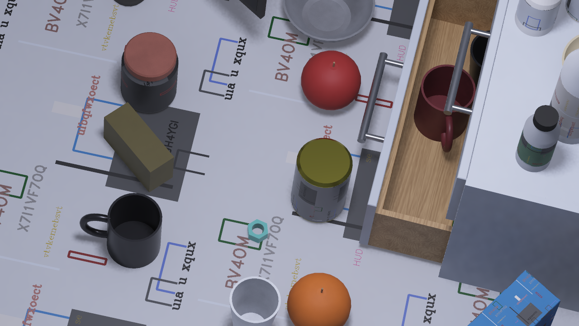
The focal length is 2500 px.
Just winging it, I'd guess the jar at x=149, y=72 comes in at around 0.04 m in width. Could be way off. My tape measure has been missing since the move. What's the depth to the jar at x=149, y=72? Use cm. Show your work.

True span ≈ 7.5 cm
Opposite edges: (121, 71), (177, 73)
Apparent span = √((177 - 121)² + (73 - 71)²) = 56 px
Depth = focal length × true span / apparent span = 2500 × 7.5 / 56 = 334.8 cm
